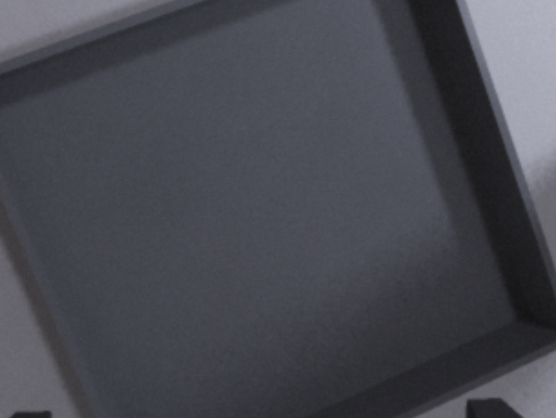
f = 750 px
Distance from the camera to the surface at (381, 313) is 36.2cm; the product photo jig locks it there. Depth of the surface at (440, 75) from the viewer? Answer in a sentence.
The depth of the surface at (440, 75) is 34.8cm.
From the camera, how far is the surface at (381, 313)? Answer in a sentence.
The camera sees the surface at (381, 313) at a depth of 36.2cm.
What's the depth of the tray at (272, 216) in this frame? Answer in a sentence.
The tray at (272, 216) is at a depth of 34.5cm.
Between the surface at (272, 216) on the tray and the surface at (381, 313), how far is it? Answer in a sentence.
The distance from the surface at (272, 216) on the tray to the surface at (381, 313) is 7.2cm.
